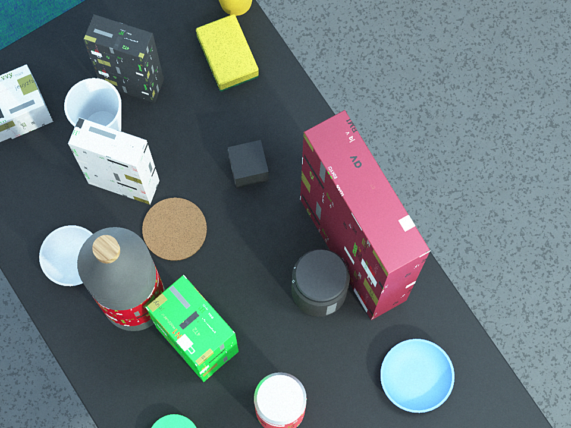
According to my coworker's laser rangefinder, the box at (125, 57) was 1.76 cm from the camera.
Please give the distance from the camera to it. 1.76 cm can't be right. It looks like about 1.76 m.
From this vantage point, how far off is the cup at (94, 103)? About 1.87 m from the camera.
